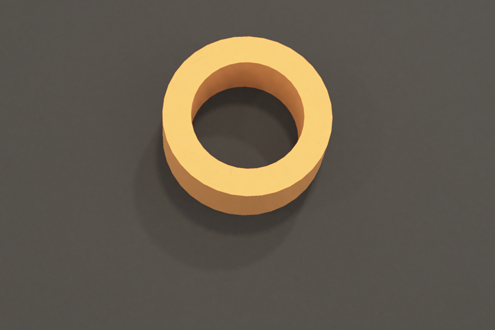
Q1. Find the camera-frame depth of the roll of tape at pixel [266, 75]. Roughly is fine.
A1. approx. 15 inches

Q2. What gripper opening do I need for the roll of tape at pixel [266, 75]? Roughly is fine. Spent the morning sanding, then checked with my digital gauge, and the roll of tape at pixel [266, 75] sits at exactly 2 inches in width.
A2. 2 inches

